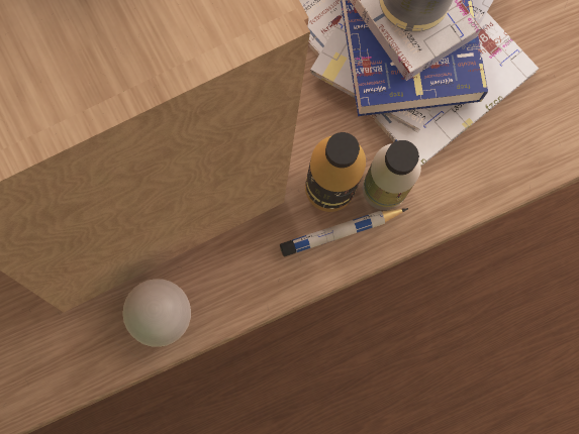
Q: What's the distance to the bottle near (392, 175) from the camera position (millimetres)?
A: 948
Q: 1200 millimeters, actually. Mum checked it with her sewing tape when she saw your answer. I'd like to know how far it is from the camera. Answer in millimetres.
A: 1200
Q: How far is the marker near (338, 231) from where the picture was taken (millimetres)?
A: 1303
